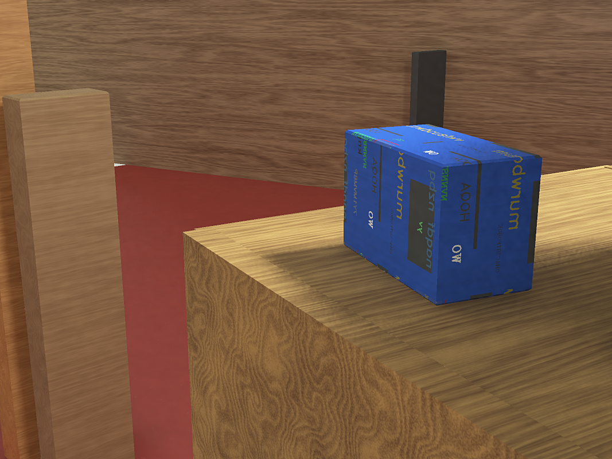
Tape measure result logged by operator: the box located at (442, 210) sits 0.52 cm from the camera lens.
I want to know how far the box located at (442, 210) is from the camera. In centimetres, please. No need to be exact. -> 0.52 cm can't be right. It looks like about 25 cm.
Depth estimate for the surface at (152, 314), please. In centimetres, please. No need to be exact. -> Around 283 cm
